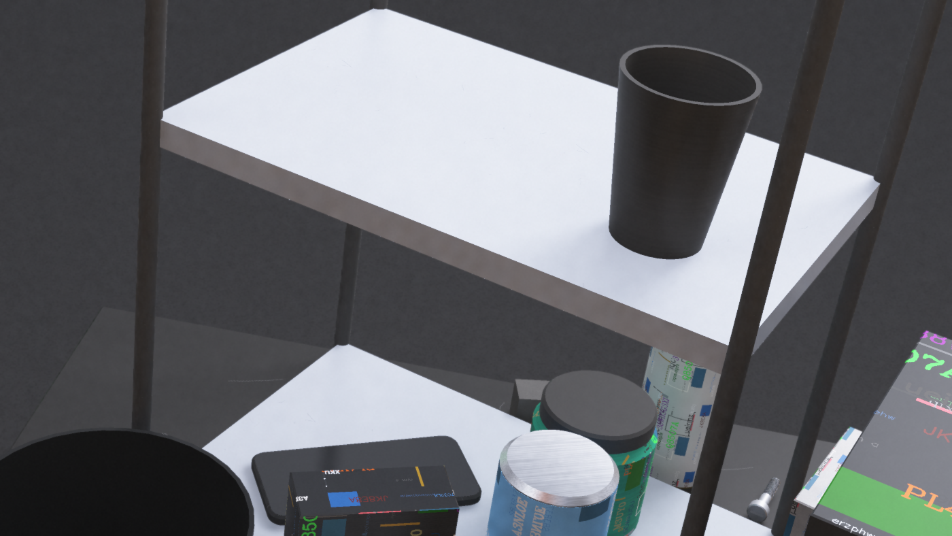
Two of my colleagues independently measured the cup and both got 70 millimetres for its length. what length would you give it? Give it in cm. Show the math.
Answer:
Physical size = 7.0 cm (given)
No estimate is needed, so the answer is 7.0 cm.
